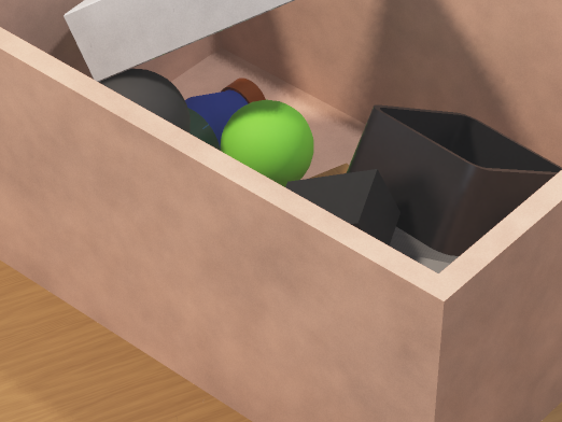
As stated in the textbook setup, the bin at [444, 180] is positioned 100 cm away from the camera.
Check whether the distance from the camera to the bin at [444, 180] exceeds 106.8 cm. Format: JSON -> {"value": false}
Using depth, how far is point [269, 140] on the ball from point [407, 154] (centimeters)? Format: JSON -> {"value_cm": 11.1}
